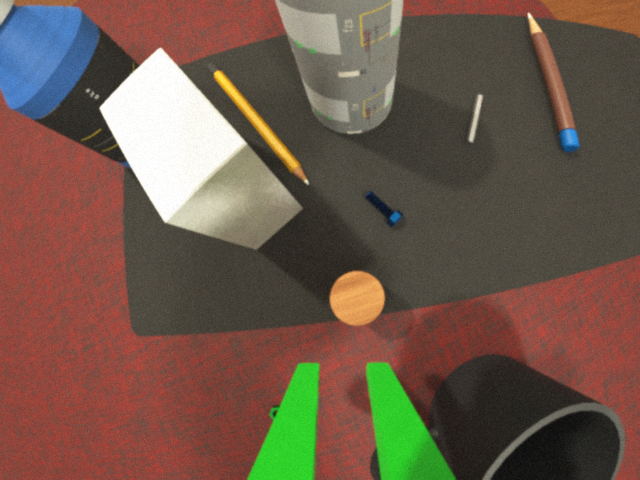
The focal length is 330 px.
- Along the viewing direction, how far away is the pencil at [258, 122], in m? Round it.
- 0.2 m.
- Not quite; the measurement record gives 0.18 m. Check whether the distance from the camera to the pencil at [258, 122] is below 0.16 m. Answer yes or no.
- No.
